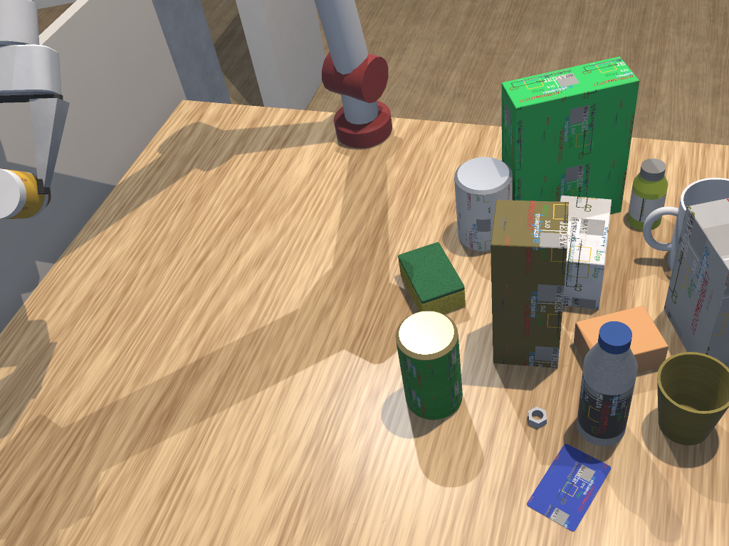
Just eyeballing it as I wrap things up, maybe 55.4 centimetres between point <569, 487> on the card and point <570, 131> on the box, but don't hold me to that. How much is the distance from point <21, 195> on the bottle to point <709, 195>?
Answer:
Straight line: 78.5 centimetres.
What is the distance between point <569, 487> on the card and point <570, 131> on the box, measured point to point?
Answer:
Looks like 42.5 centimetres.
